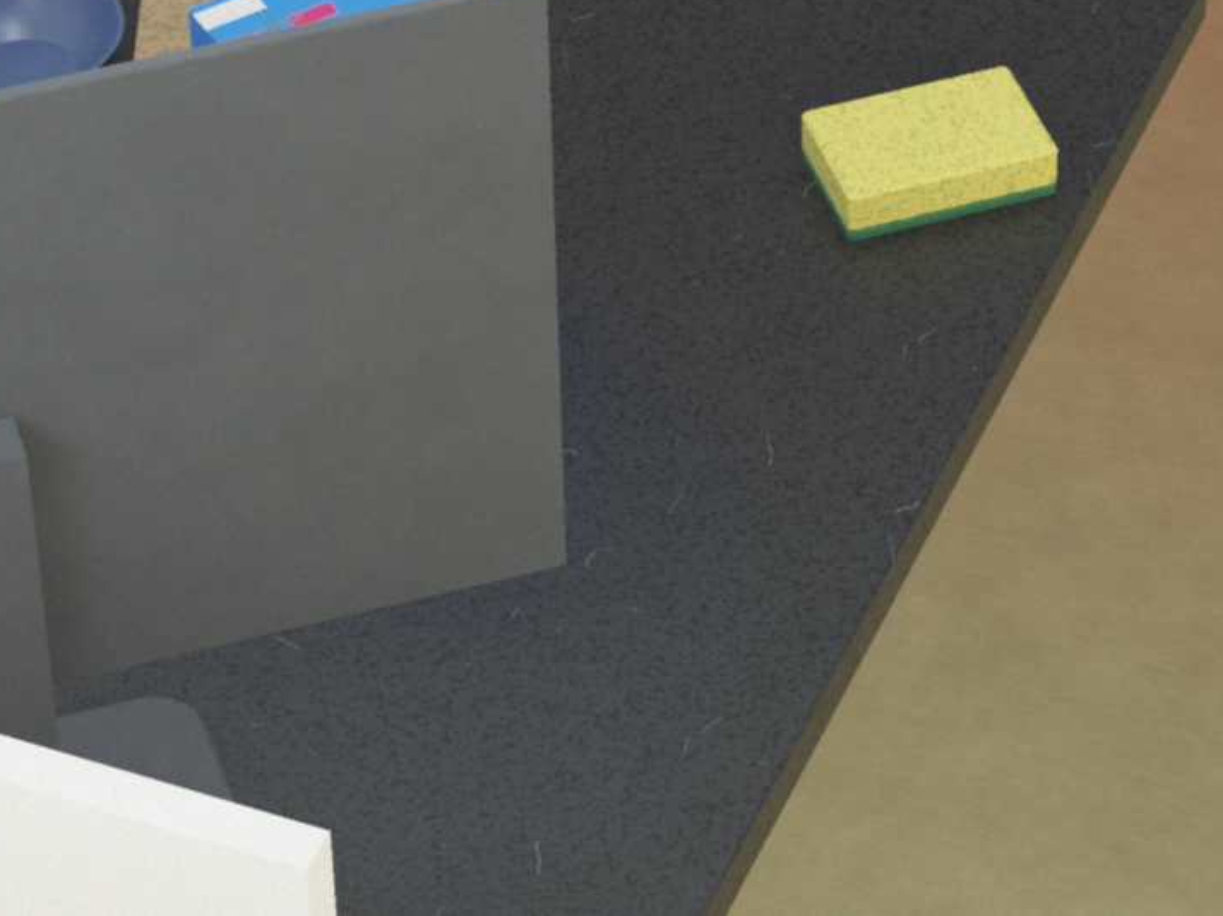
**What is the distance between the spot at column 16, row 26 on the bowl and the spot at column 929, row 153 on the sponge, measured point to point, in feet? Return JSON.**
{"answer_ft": 1.6}

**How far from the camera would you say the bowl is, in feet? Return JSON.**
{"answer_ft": 10.4}

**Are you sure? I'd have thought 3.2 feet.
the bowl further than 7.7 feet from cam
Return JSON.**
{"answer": true}

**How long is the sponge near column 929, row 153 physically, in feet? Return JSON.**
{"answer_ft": 0.4}

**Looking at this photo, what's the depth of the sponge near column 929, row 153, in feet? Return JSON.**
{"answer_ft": 9.9}

